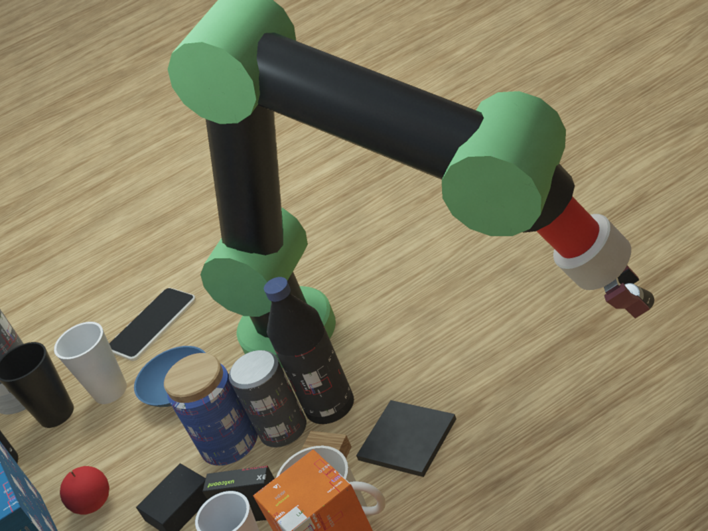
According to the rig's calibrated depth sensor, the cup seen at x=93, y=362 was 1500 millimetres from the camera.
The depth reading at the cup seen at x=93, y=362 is 1500 millimetres.
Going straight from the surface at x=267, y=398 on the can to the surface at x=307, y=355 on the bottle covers 75 millimetres.
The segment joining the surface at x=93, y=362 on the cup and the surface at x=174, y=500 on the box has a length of 272 millimetres.
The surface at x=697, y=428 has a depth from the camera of 1213 millimetres.
